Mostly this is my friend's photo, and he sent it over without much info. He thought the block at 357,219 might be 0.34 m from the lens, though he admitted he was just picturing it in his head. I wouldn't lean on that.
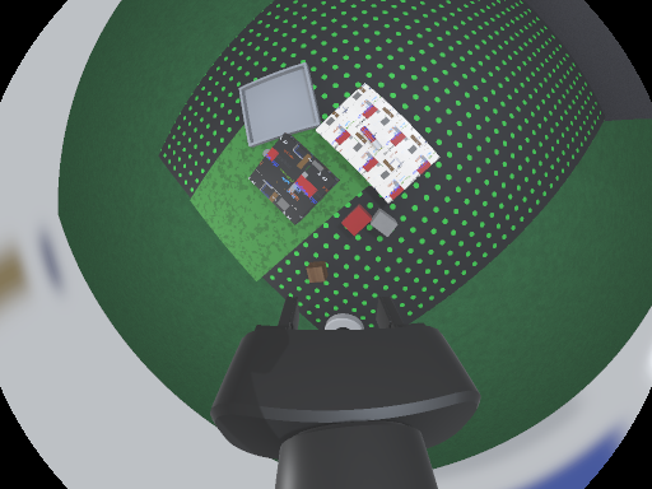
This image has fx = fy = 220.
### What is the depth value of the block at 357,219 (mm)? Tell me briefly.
The block at 357,219 is at a depth of 374 mm.

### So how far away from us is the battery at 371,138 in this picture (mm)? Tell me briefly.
Along the camera's viewing axis, the battery at 371,138 is 314 mm out.

